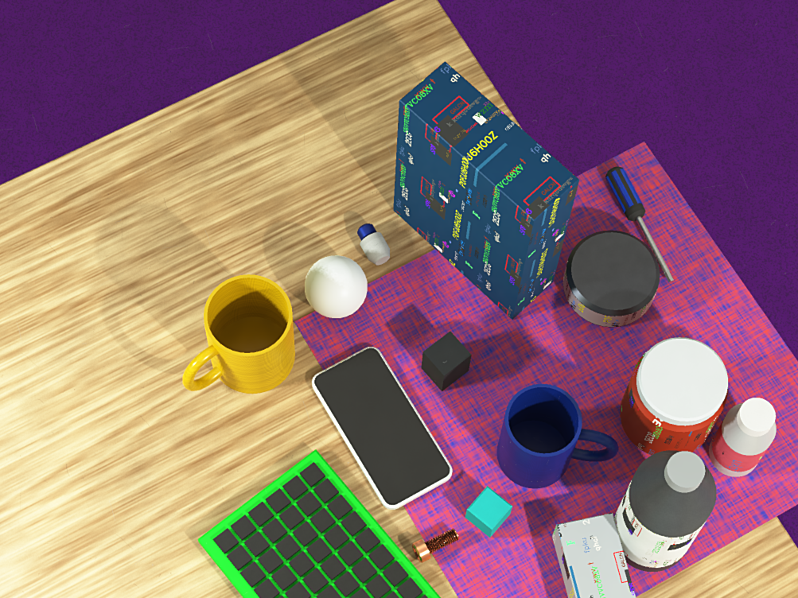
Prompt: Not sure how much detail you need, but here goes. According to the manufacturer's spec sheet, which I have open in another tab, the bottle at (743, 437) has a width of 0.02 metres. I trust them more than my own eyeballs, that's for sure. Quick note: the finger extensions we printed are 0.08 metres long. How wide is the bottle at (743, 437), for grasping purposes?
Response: The stated value is 0.02 metres.

